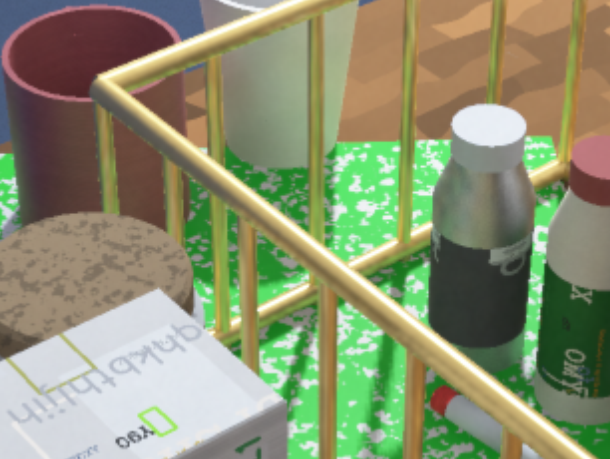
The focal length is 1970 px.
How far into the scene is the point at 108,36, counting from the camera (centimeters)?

~92.5 centimetres

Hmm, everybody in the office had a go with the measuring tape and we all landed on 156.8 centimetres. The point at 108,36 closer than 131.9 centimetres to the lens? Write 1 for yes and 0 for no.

0

